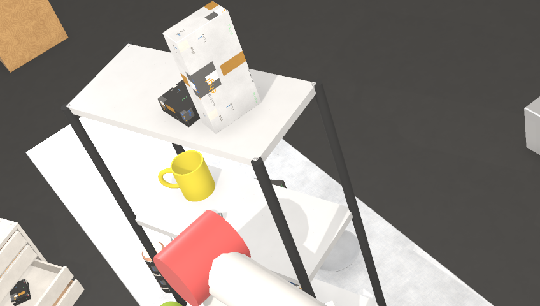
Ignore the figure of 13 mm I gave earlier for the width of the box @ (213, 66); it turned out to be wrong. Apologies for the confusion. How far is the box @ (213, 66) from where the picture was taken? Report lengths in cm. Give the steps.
Actual size ~ 9.7 cm
Edge pixels: (183, 80), (243, 54)
Size in the image = sqrt((243 - 183)**2 + (80 - 54)**2) = 65 px
Focal length ~ 790 px
Distance from the camera = focal length * actual size / size in the image = 790 * 9.7 / 65 = 117.9 cm
